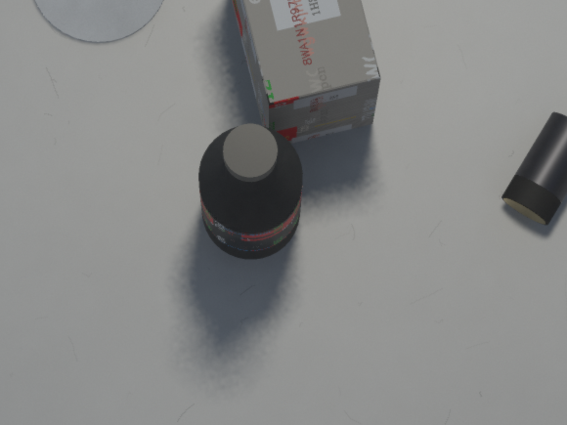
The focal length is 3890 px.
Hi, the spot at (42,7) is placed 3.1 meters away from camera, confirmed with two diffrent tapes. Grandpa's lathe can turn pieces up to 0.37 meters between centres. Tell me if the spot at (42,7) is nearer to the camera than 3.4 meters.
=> yes
